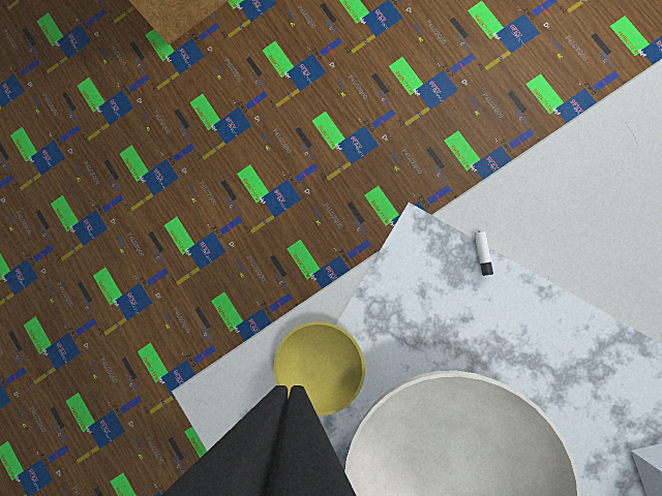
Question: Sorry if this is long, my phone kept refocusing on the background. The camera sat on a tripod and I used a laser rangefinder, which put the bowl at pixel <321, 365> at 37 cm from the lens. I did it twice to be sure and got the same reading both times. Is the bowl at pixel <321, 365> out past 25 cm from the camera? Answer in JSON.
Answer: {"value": true}

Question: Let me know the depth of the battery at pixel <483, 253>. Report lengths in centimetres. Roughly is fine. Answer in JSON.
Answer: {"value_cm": 35}

